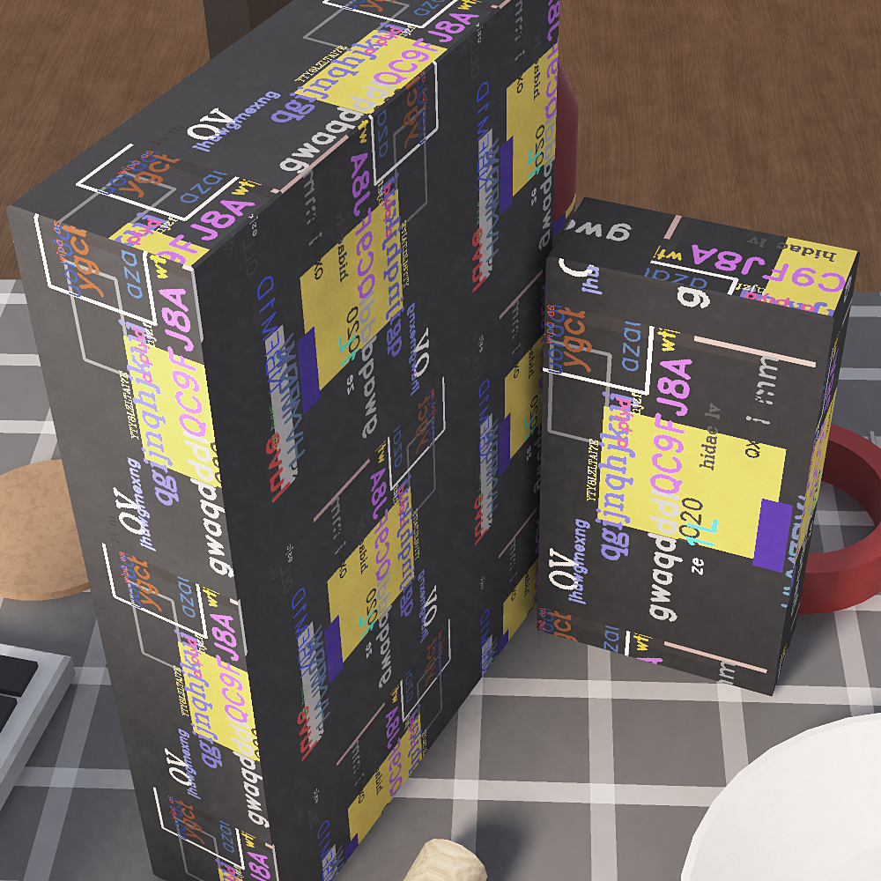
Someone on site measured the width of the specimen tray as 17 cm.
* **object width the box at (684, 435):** 10 cm
